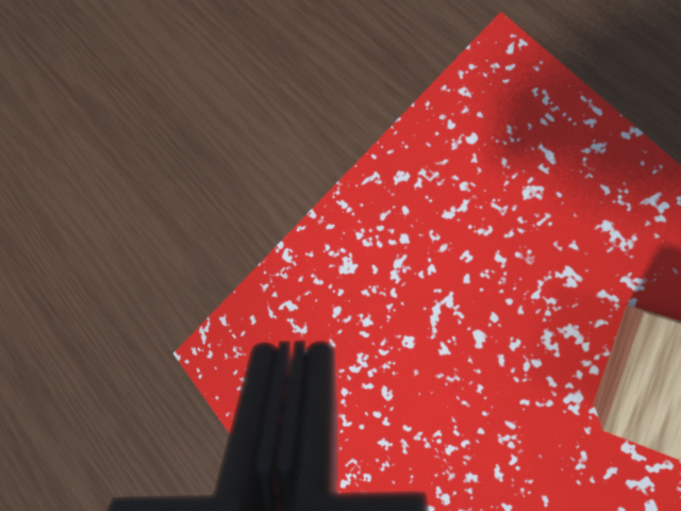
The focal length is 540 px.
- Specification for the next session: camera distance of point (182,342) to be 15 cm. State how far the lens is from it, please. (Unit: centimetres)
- ~25.3 cm
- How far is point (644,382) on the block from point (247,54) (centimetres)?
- ~20.4 cm
